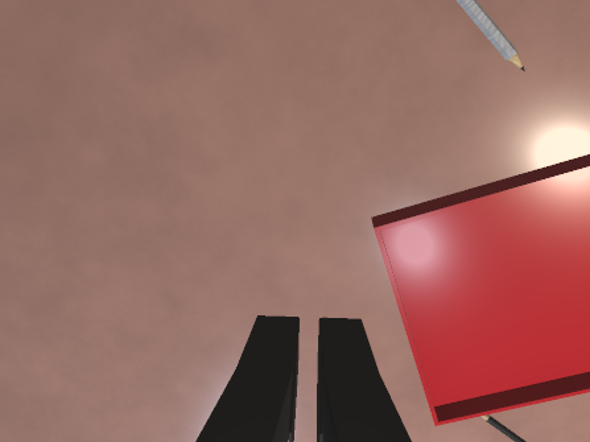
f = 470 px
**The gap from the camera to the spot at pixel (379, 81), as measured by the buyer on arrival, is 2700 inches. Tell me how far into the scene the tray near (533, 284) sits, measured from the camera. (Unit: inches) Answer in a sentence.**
The camera is 14.5 inches from the tray near (533, 284).

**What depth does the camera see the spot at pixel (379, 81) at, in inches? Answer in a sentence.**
That 2700 inches doesn't fit this picture. I'd estimate 12.5 inches.

